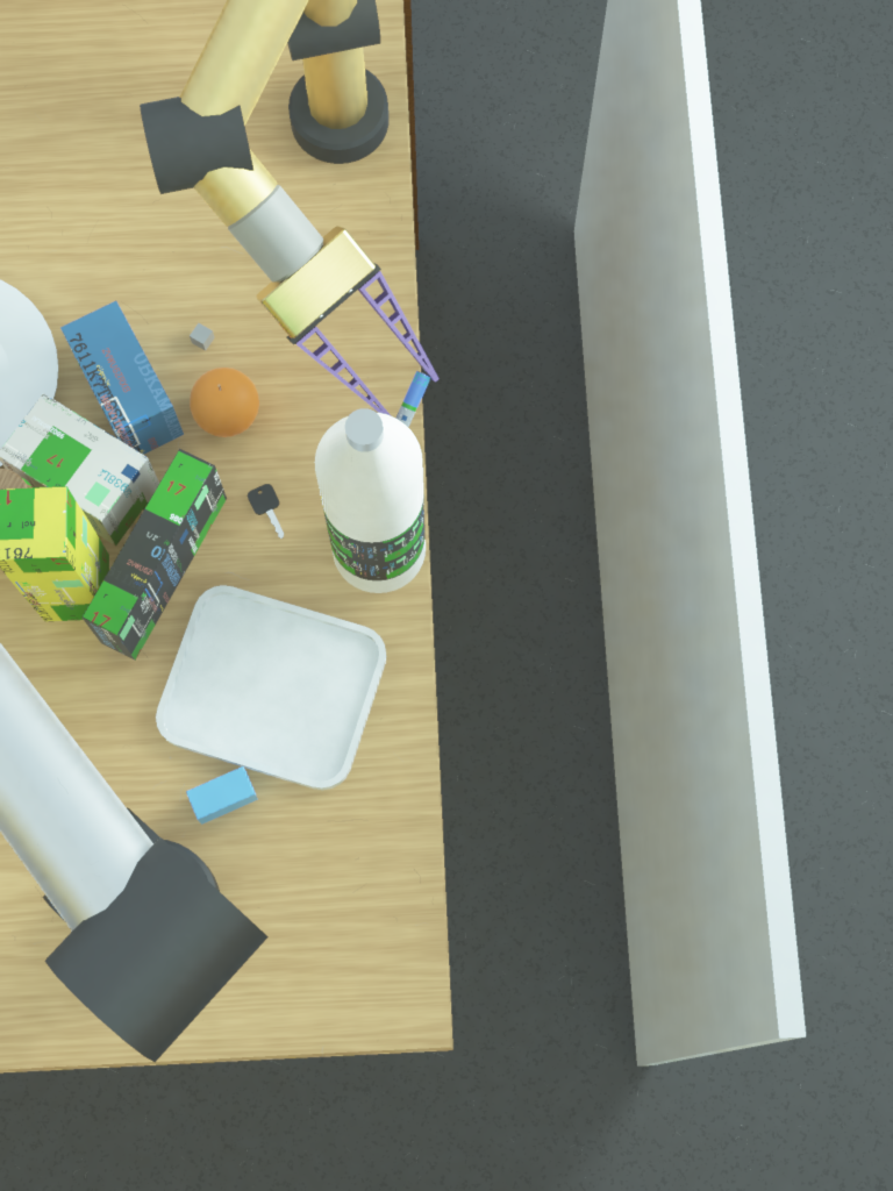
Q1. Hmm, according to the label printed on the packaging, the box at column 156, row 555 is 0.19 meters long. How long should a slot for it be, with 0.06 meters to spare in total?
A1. 0.25 meters.

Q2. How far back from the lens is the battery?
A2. 1.59 meters.

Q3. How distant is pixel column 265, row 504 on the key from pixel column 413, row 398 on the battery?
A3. 0.19 meters.

